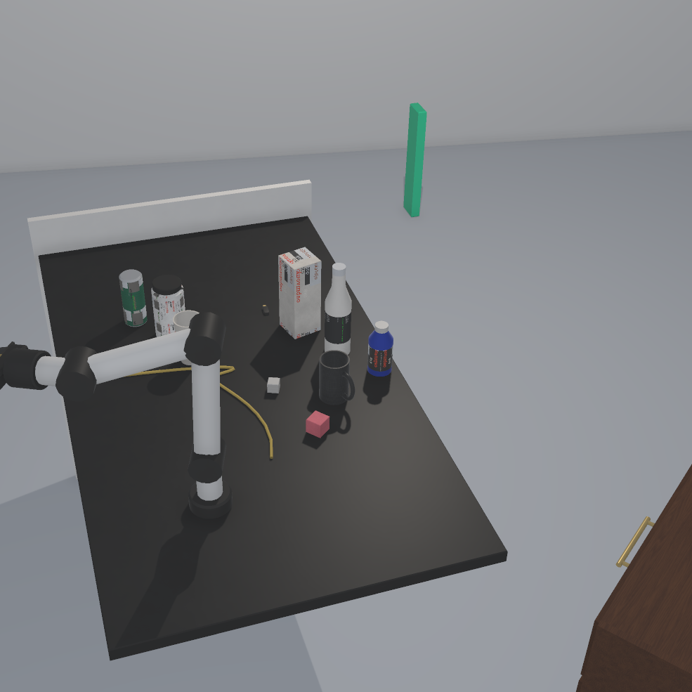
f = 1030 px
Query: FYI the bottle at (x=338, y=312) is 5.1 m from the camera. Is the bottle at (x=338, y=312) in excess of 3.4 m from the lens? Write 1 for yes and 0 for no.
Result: 1
